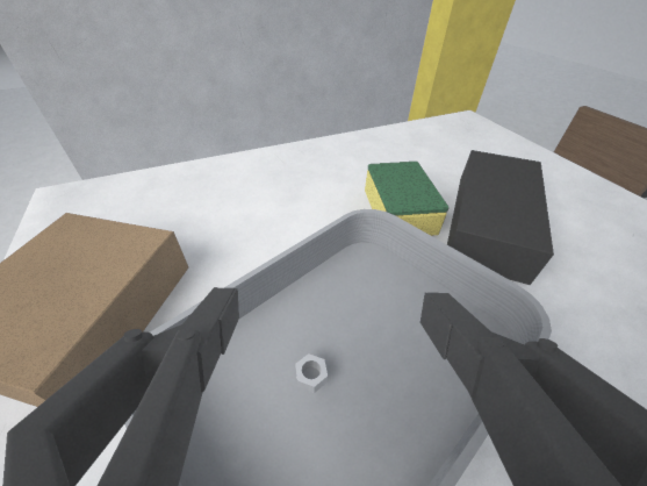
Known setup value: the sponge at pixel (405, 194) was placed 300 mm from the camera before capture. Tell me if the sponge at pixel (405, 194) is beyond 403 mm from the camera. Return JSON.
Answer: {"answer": false}
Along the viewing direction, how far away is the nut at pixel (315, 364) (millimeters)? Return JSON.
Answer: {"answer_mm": 201}
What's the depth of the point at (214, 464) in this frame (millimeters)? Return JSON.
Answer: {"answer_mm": 163}
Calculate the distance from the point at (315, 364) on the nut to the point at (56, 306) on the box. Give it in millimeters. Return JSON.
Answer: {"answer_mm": 169}
